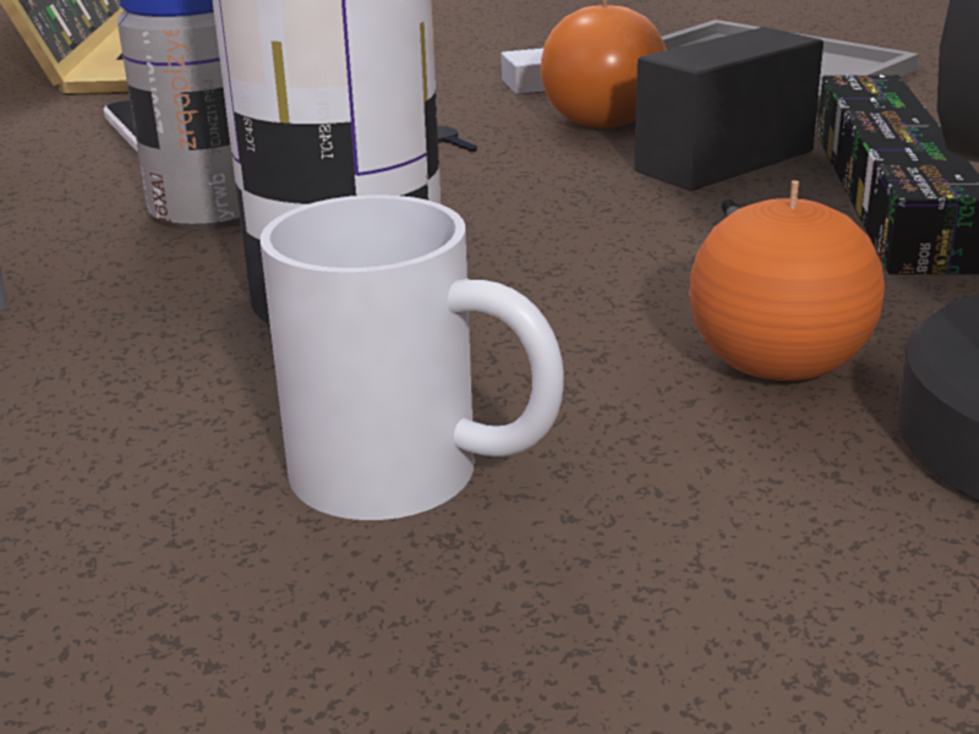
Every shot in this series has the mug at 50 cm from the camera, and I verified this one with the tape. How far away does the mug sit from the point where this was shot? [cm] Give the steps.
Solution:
Distance = 50.0 cm (your figure)
No estimate is needed, so the answer is 50.0 cm.
